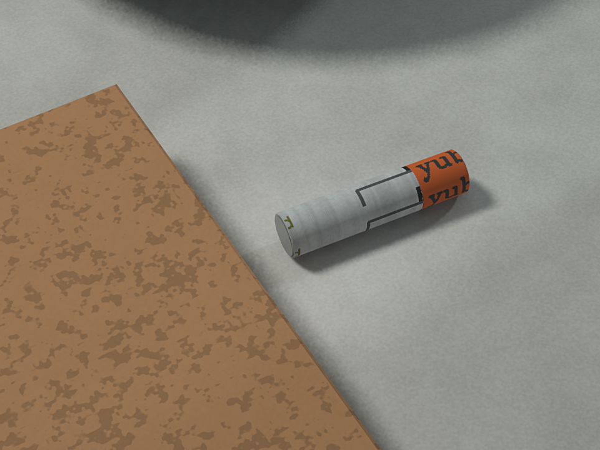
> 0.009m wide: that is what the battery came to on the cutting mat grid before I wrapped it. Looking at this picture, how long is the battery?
~0.039m
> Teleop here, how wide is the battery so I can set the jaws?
0.009m
